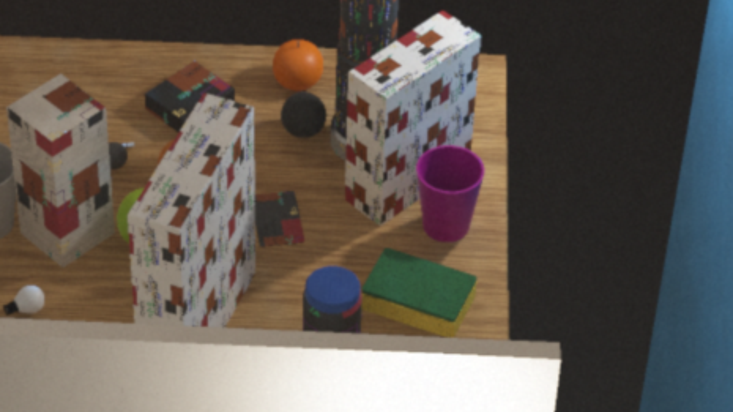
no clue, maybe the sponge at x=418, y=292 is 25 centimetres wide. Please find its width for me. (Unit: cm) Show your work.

Distance ~ 271.4 cm
Edge pixels: (407, 324), (428, 261)
Size in the image = sqrt((428 - 407)**2 + (324 - 261)**2) = 66 px
Focal length ~ 2380 px
True size = distance * size in the image / focal length = 271.4 * 66 / 2380 = 7.5 cm
